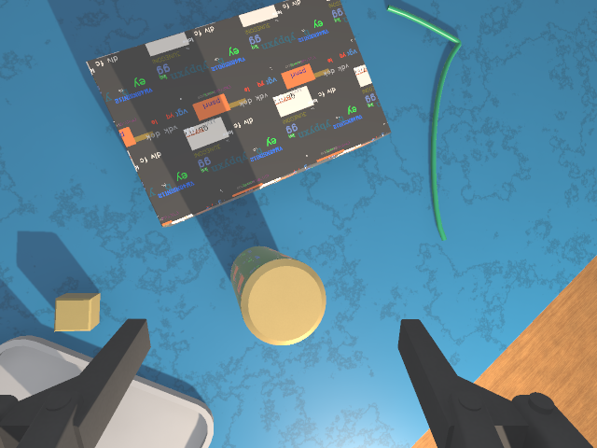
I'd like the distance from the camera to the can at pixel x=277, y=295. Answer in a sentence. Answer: The distance from the camera to the can at pixel x=277, y=295 is 8.7 inches.
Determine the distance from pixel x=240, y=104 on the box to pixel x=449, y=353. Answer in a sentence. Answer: The 3D distance between pixel x=240, y=104 on the box and pixel x=449, y=353 comes to 13 inches.
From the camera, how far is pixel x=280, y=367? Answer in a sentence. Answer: The distance from the camera to pixel x=280, y=367 is 14.1 inches.
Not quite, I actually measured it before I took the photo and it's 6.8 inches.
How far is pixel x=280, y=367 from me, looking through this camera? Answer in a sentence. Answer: Pixel x=280, y=367 is at a depth of 6.8 inches.
